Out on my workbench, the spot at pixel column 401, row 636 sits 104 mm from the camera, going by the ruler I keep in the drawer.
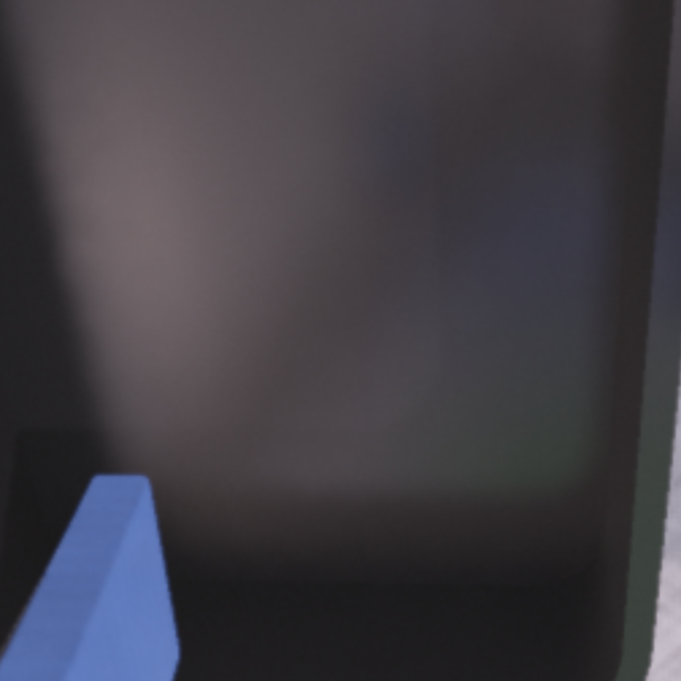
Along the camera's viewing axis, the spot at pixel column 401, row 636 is 104 mm out.
